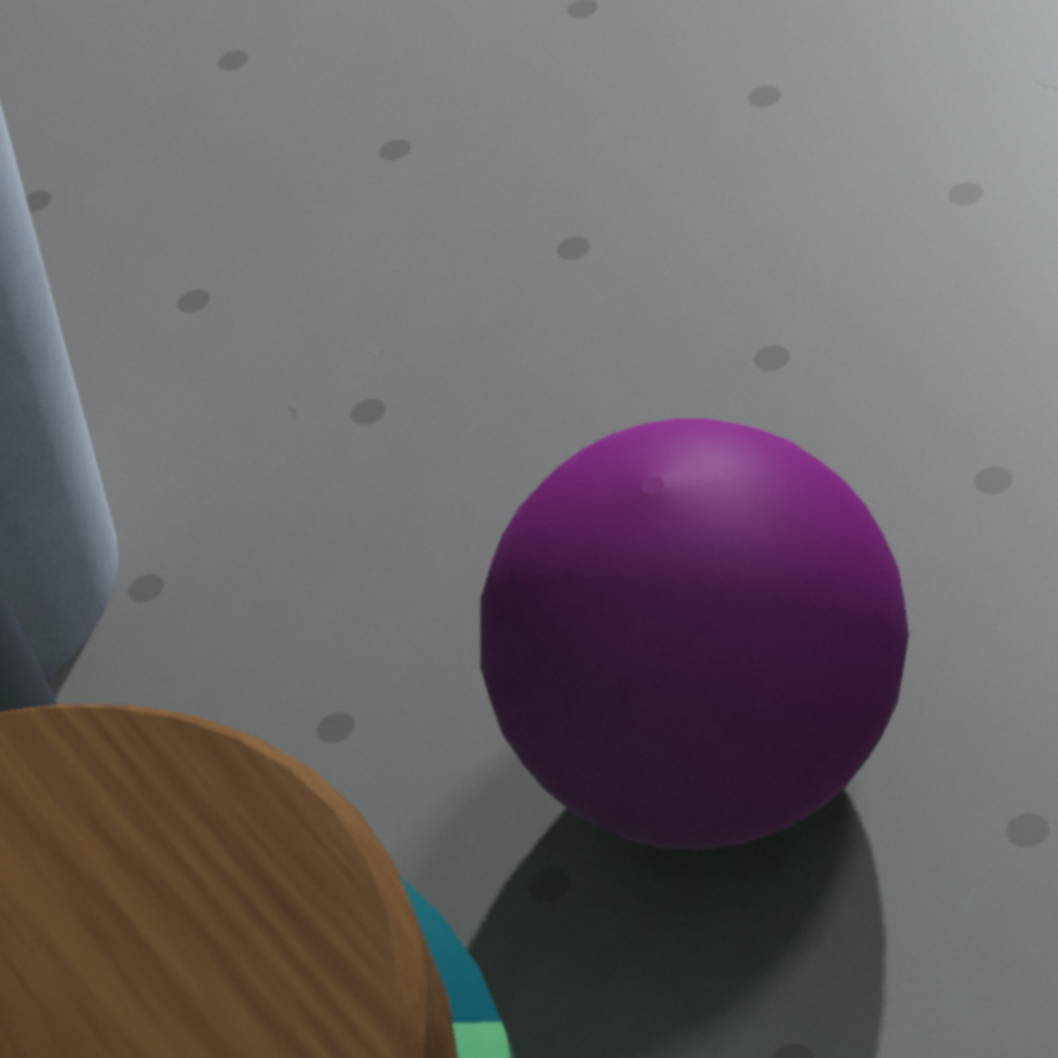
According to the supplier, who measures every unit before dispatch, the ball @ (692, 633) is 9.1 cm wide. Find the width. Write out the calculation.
True size = 9.1 cm (as stated)
Answer: 9.1 cm
